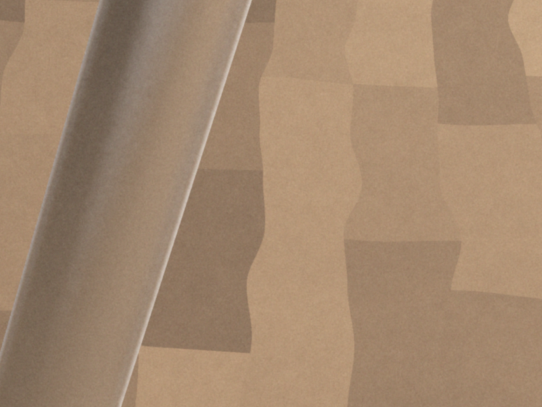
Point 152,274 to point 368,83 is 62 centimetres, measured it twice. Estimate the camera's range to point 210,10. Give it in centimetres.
Approx. 63.2 centimetres
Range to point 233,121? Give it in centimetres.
Approx. 124.3 centimetres
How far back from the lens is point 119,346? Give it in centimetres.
Approx. 69.4 centimetres
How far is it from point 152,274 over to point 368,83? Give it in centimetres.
62 centimetres
